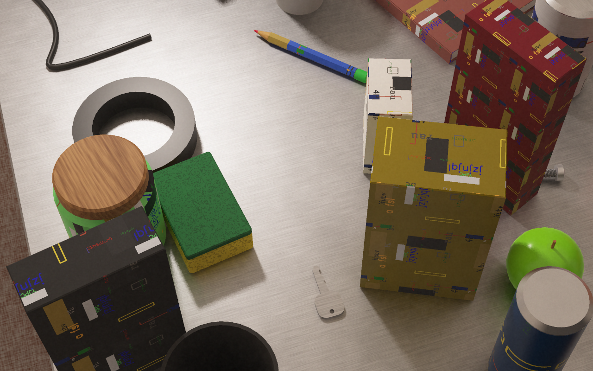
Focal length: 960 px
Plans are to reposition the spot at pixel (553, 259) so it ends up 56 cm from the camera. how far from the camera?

Approx. 77 cm.

